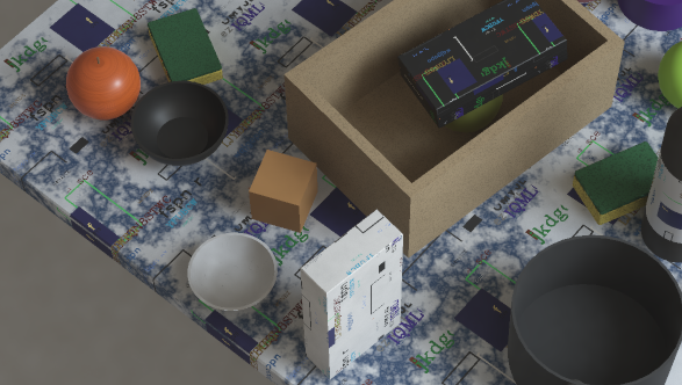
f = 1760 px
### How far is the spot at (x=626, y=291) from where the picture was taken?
1.81 meters

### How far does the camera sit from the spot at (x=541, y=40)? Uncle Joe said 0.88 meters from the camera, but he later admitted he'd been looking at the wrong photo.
1.84 meters

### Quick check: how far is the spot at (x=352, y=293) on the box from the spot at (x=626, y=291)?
0.32 meters

